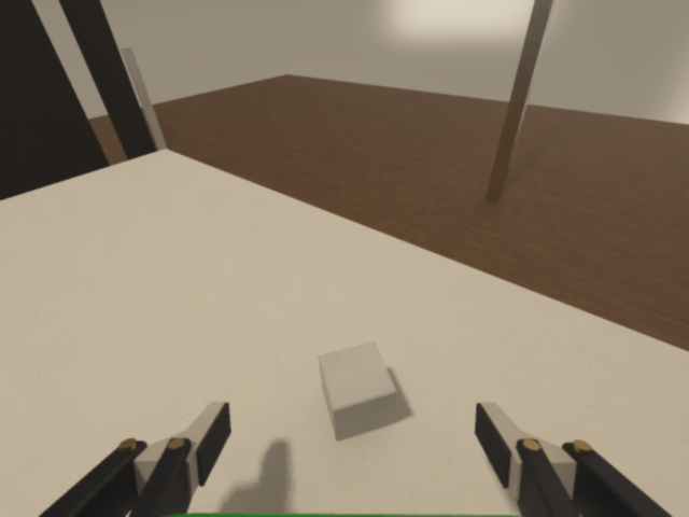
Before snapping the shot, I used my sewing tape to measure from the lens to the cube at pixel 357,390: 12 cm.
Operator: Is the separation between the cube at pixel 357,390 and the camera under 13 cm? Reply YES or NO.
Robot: YES
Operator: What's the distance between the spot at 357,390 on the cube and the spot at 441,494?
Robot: 4 cm
